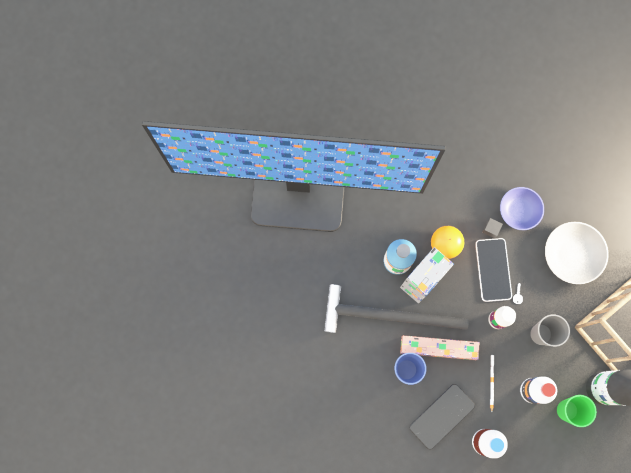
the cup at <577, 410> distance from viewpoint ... 2.05 metres.
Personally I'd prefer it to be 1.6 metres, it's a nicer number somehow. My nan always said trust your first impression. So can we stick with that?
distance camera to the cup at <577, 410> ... 2.05 metres.
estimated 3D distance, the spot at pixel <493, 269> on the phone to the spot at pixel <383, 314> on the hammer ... 0.29 metres.
